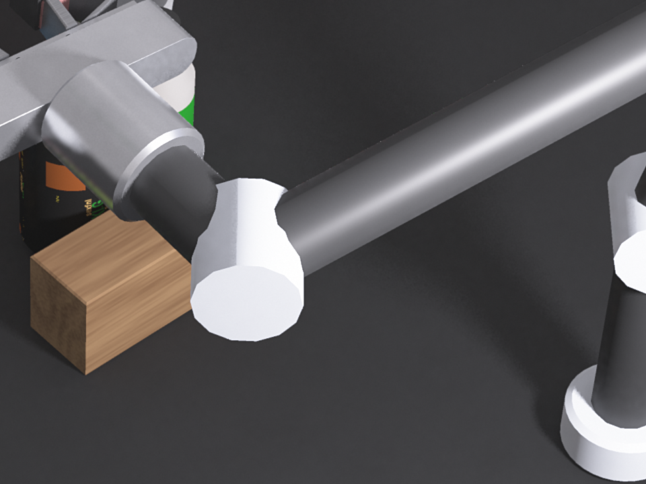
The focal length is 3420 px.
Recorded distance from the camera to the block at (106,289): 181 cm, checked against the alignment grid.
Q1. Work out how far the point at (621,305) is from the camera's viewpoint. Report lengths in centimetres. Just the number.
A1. 174

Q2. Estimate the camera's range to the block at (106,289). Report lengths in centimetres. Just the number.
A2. 181

